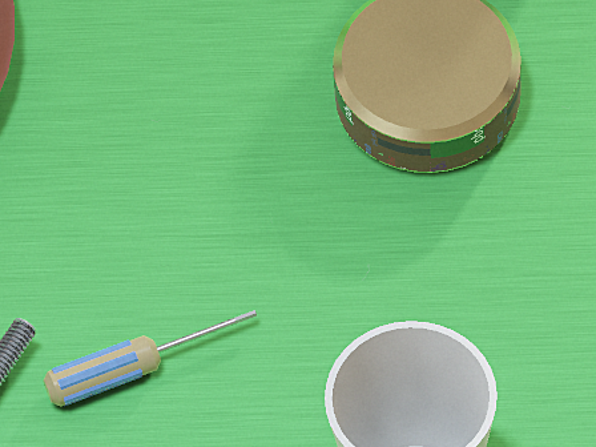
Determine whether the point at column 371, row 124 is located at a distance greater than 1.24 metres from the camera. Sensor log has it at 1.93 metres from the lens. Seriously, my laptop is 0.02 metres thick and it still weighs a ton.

yep

